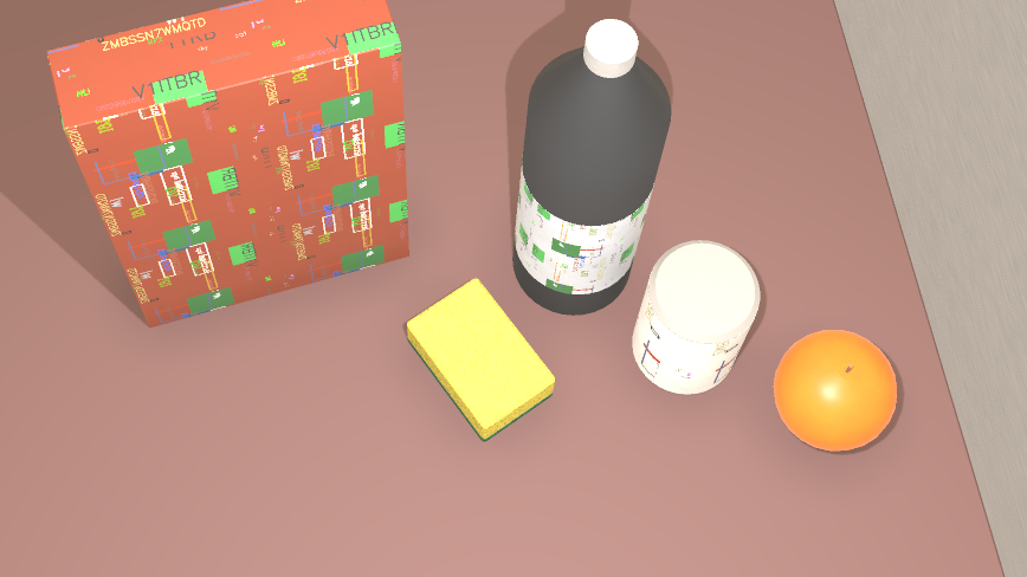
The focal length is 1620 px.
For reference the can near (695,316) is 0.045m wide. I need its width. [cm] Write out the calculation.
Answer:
Actual size ≈ 4.5 cm, as given
There's nothing to calculate: the width is 4.5 cm.
